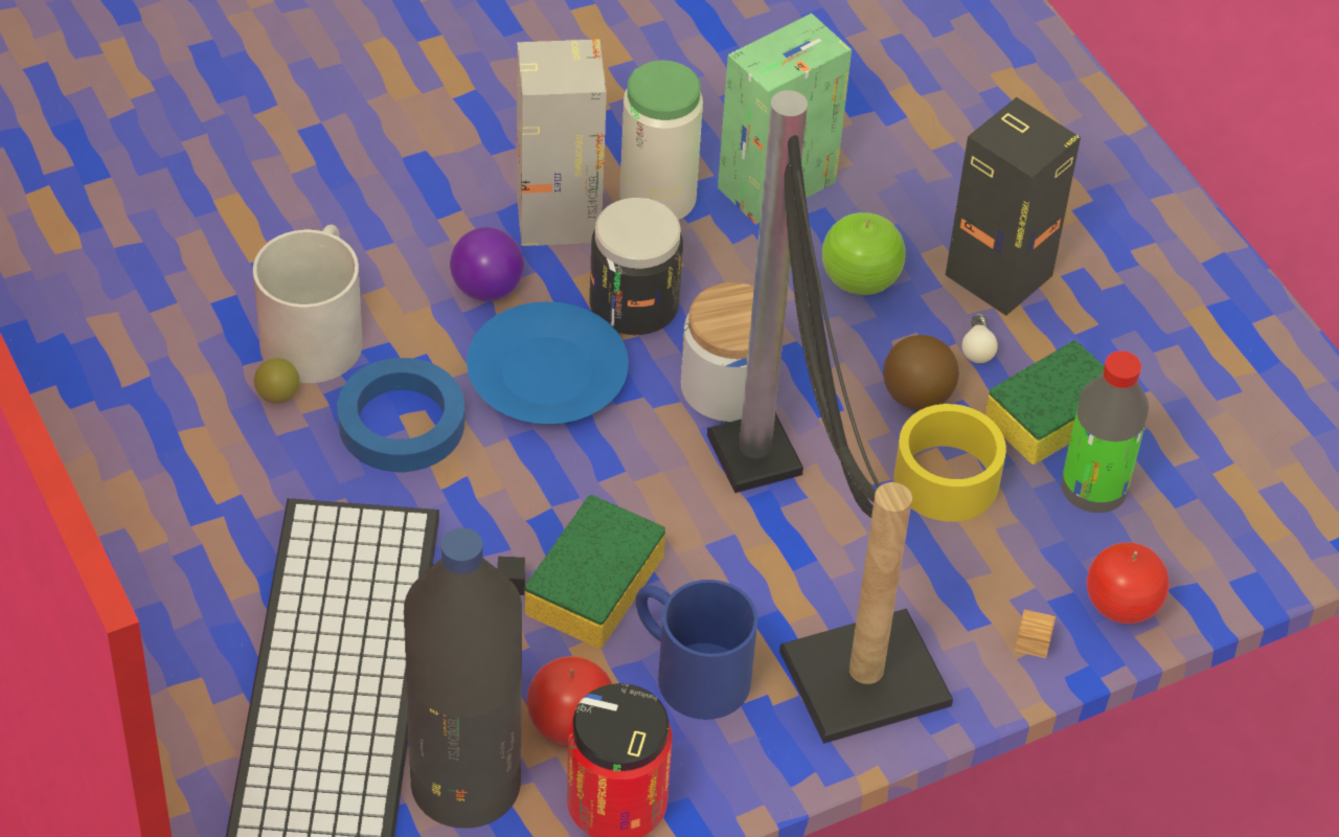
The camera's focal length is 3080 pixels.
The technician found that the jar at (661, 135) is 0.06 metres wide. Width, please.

0.06 metres

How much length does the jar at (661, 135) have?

approx. 0.11 metres

